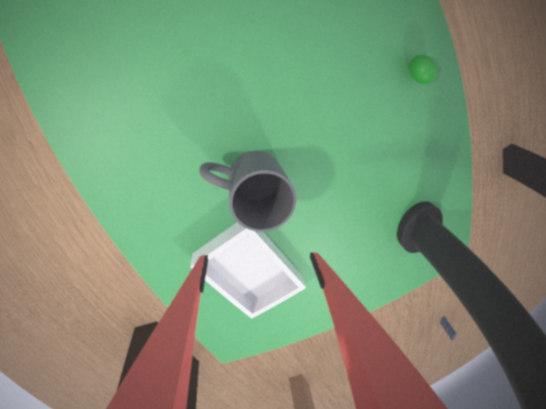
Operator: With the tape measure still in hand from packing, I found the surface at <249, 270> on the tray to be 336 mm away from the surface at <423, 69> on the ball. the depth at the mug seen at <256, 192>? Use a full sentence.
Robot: In camera coordinates, the mug seen at <256, 192> has a depth of 311 mm.
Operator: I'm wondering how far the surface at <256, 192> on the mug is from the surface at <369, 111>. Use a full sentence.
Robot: The 3D distance between the surface at <256, 192> on the mug and the surface at <369, 111> comes to 166 mm.
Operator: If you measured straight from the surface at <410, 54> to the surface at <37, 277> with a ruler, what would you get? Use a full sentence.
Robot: In the real scene, the surface at <410, 54> and the surface at <37, 277> are separated by 1930 mm, point to point.
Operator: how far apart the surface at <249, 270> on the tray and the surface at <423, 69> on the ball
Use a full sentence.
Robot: The surface at <249, 270> on the tray and the surface at <423, 69> on the ball are 336 mm apart.
